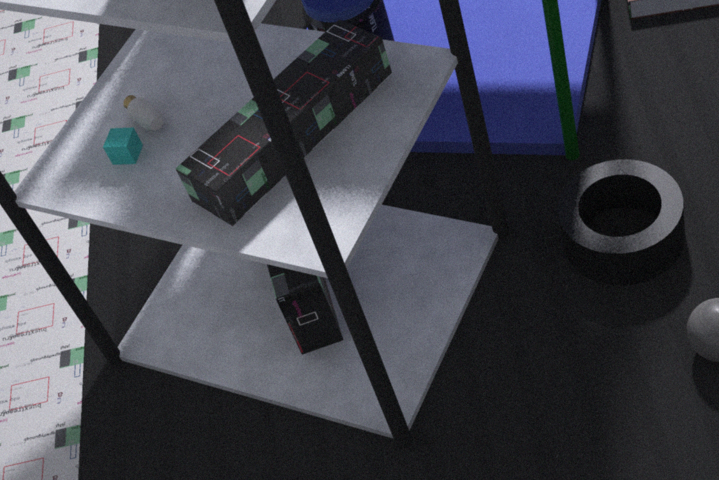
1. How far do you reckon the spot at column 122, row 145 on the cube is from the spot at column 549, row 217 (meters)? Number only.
0.432
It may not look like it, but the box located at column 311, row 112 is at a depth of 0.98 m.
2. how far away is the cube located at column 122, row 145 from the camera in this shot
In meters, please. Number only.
1.025
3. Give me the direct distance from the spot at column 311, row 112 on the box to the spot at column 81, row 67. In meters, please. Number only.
1.89
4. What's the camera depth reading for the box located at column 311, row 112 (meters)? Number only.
0.98
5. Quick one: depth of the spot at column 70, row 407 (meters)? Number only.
2.152
